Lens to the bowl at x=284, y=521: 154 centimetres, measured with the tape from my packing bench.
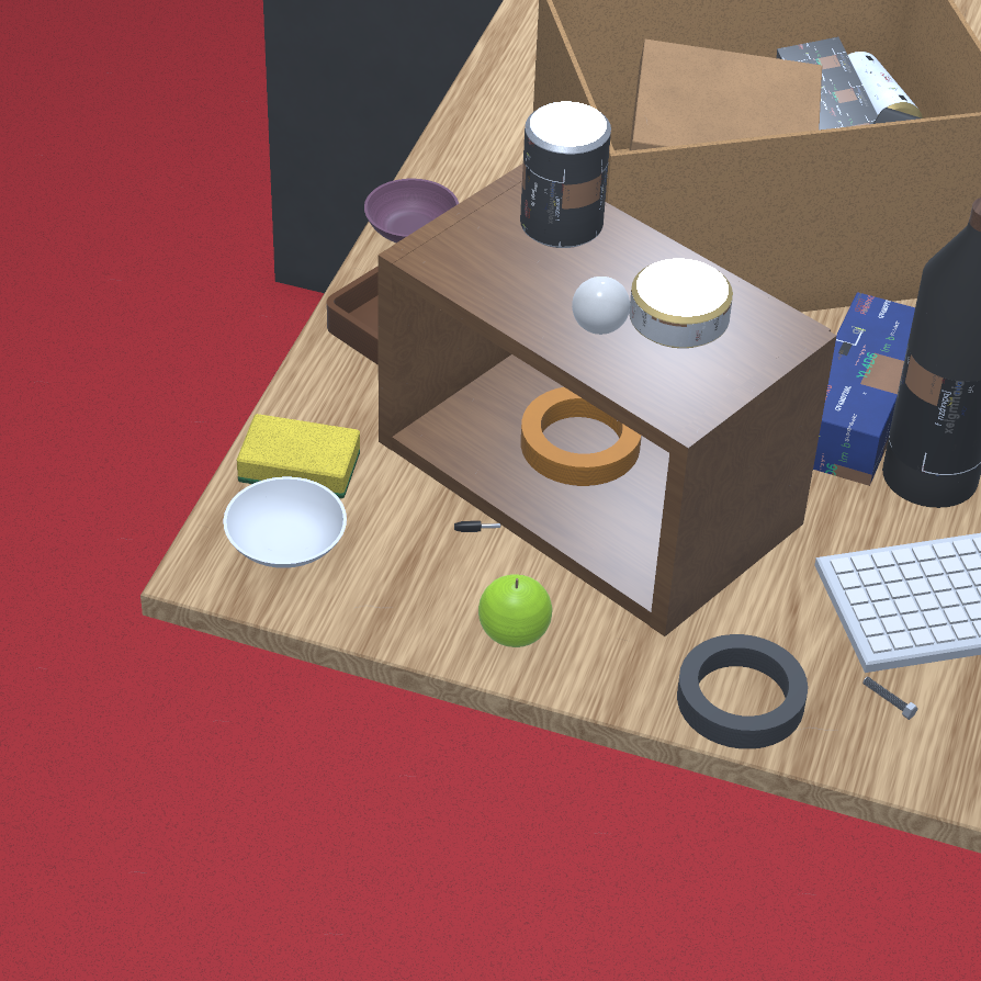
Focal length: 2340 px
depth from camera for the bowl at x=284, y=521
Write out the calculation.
Distance ≈ 154.0 cm (given)
So the depth is 154.0 cm.
